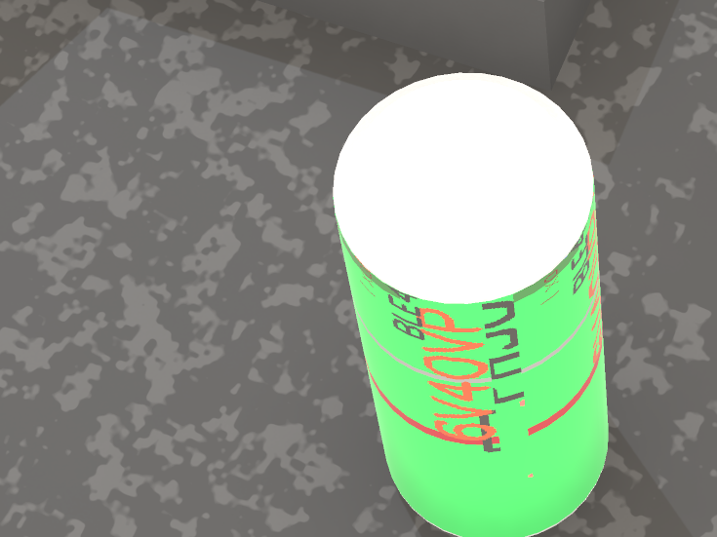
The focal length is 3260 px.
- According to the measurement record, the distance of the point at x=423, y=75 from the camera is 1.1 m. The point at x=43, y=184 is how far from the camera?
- Around 1.094 m.
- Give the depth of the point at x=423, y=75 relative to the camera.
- 1.1 m.
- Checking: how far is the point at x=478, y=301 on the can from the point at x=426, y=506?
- Around 0.155 m.
